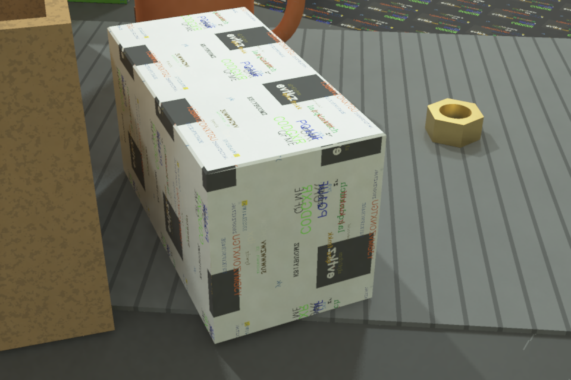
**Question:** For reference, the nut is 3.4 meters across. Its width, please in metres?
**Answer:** About 0.029 meters, going by the photo. Is 3.4 meters a typo?

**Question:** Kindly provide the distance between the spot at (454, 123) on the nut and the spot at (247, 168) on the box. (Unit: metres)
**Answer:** 0.181 meters

